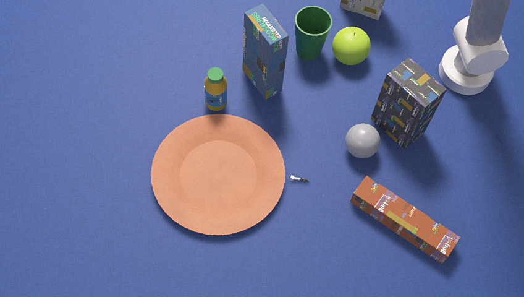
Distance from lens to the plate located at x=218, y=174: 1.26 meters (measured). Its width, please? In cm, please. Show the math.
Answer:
Depth ~ 126.0 cm (your figure)
Edge pixels: (151, 170), (284, 178)
Apparent span = sqrt((284 - 151)**2 + (178 - 170)**2) = 133 px
Focal length ~ 670 px
True span = depth * apparent span / focal length = 126.0 * 133 / 670 = 25.0 cm
